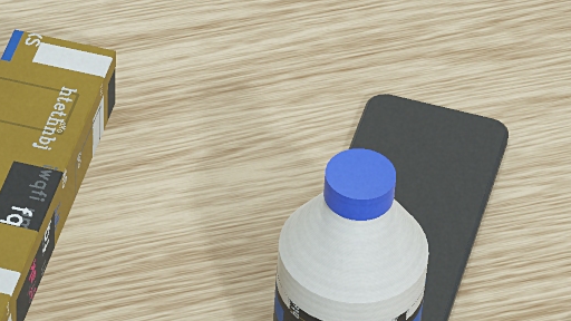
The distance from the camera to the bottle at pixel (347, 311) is 1.31 meters.
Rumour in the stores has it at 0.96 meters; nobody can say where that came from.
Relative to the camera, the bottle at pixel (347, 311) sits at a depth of 1.31 meters.
